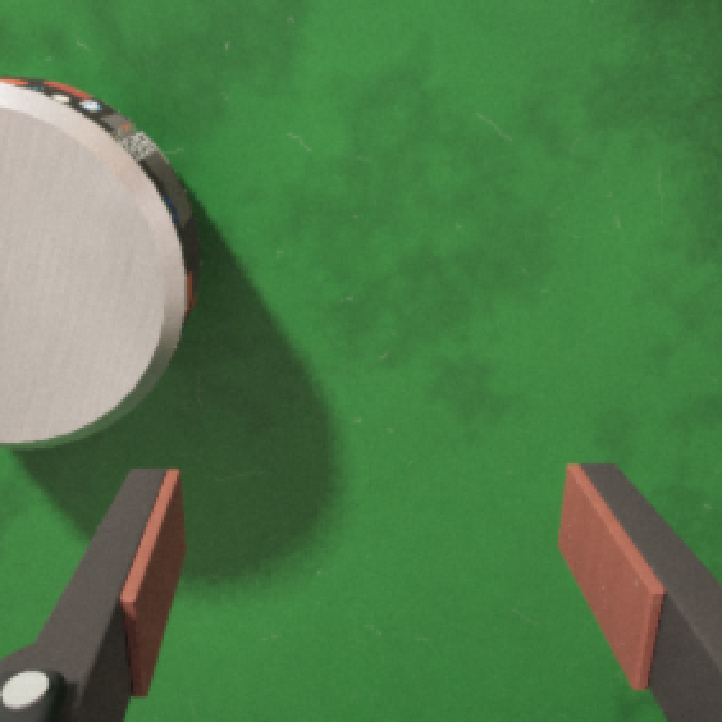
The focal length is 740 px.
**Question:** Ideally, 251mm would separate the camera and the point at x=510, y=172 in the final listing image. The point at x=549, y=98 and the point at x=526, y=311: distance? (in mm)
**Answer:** 56mm

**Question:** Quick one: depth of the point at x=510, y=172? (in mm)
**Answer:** 192mm

